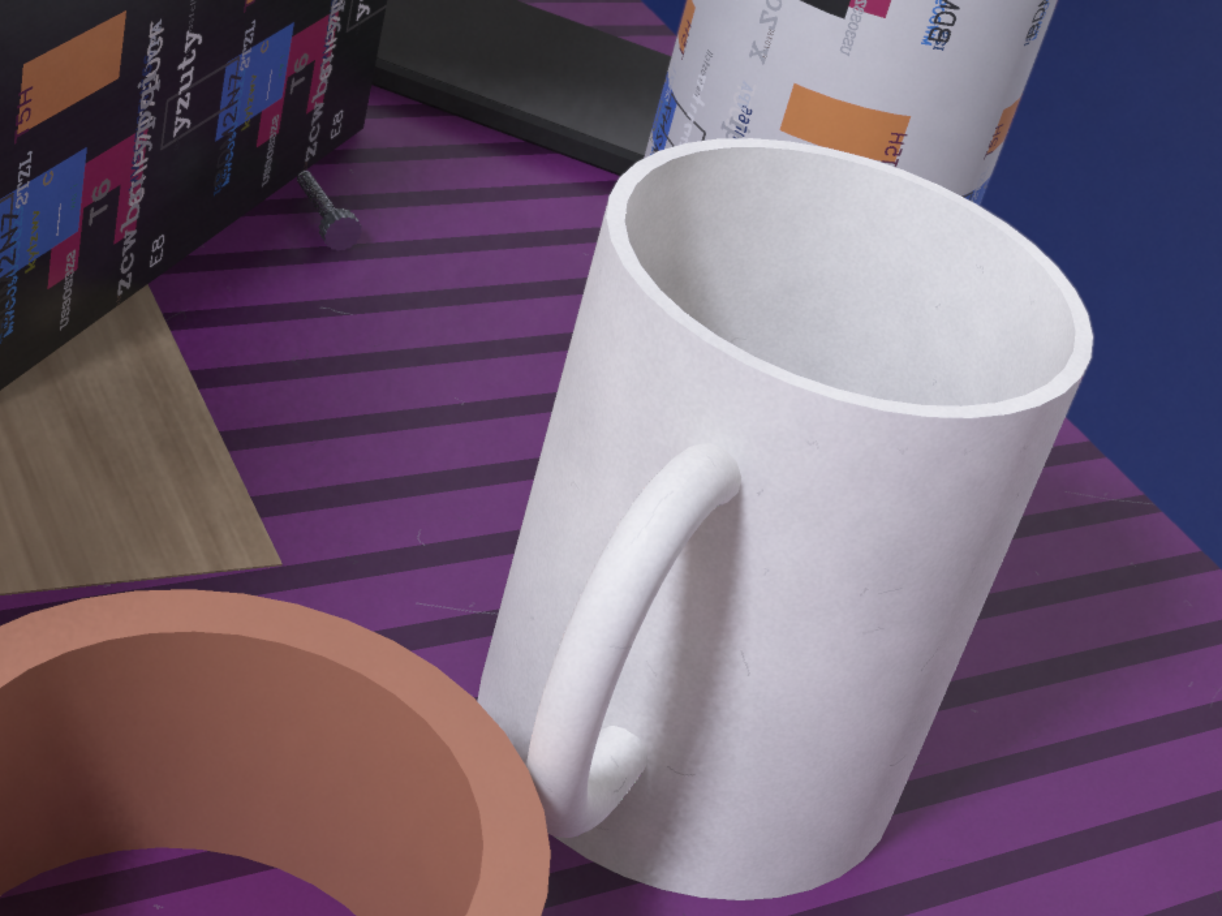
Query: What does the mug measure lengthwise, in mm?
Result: 134 mm end to end.
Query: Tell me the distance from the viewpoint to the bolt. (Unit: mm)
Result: About 511 mm from the camera.
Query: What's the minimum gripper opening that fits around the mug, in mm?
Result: Probably around 79 mm.
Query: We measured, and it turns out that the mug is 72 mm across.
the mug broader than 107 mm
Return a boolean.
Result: False
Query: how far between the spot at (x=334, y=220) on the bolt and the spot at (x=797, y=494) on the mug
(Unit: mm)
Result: It comes to 202 mm.
